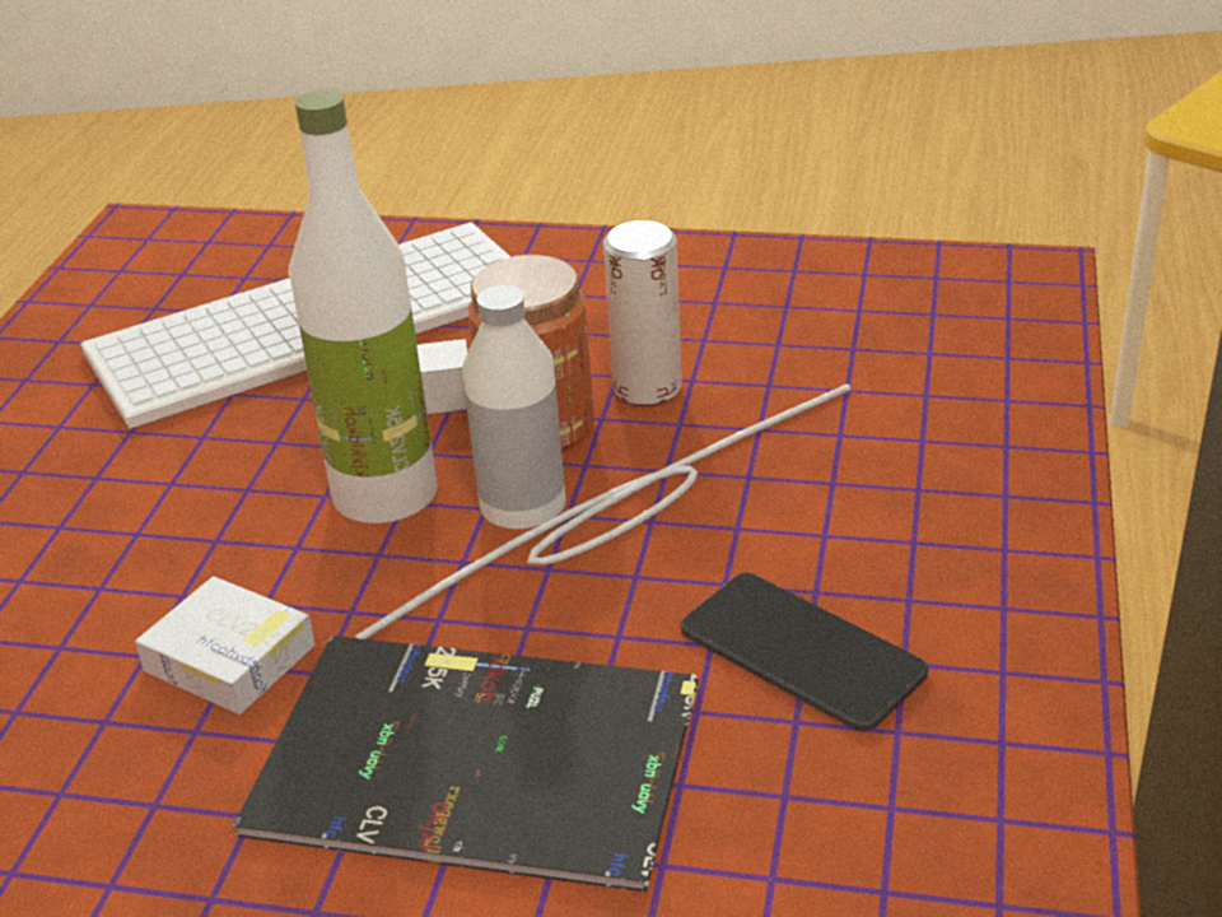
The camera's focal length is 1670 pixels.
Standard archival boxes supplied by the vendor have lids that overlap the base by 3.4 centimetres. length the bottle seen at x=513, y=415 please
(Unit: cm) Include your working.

Depth ≈ 112.2 cm
Edges: (500, 285), (523, 528)
Span in the image = √((523 − 500)² + (528 − 285)²) = 244 px
Real span = depth × span in the image ÷ focal length = 112.2 × 244 ÷ 1670 = 16.4 cm
